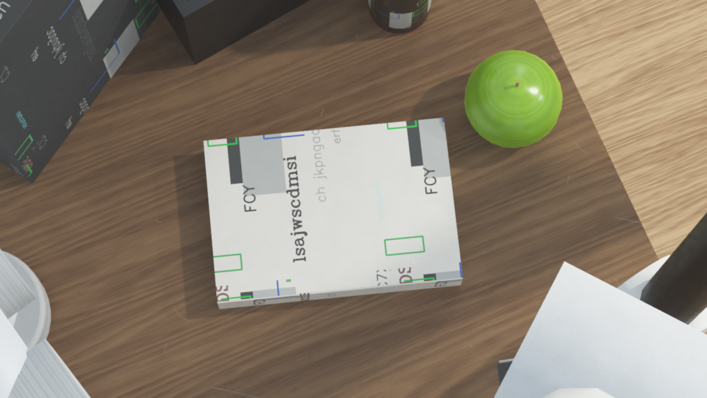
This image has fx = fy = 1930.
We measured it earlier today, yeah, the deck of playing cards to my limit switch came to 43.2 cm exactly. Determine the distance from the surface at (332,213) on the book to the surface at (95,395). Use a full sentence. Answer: The direct distance between the surface at (332,213) on the book and the surface at (95,395) works out to 24.1 cm.
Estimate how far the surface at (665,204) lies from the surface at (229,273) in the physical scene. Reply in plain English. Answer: Straight-line distance, the surface at (229,273) to the surface at (665,204): 113.8 cm.
